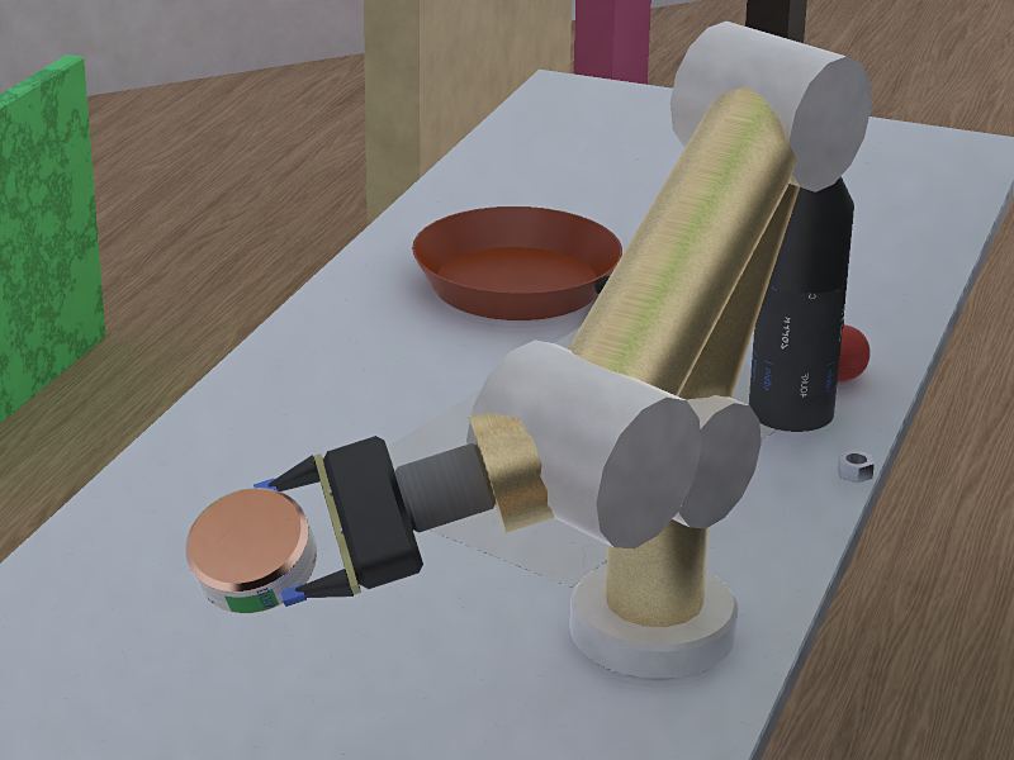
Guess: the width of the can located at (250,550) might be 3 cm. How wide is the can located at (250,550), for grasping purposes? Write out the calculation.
Distance from the camera ≈ 147.2 cm
Endpoints: (195, 578), (307, 522)
Span in the image = √((307 − 195)² + (578 − 522)²) = 125 px
Focal length ≈ 2200 px
True span = distance from the camera × span in the image ÷ focal length = 147.2 × 125 ÷ 2200 = 8.4 cm
